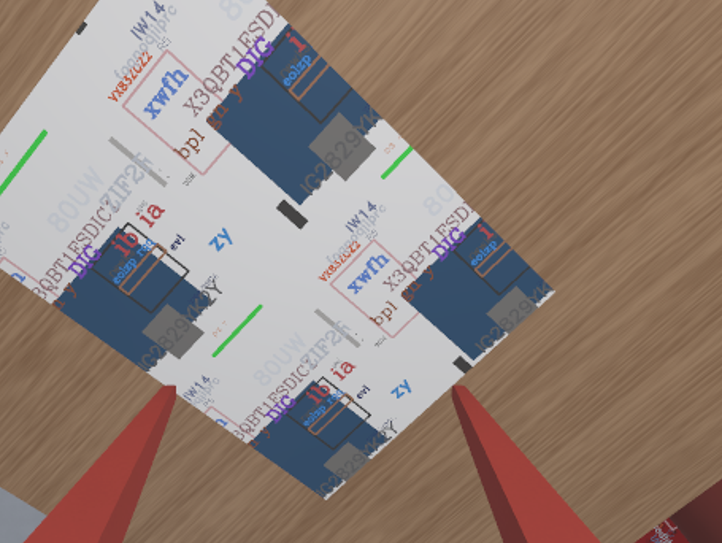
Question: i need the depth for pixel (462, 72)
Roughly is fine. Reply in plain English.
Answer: It's about 32 cm away.

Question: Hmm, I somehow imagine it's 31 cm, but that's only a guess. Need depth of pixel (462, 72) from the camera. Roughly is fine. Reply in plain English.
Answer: I'd estimate 32 cm.

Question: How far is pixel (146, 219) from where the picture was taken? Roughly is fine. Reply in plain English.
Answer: 32 cm.

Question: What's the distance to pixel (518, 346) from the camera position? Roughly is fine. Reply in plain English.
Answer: 38 cm or so.

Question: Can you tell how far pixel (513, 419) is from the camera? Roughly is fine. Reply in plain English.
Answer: Close to 39 cm.

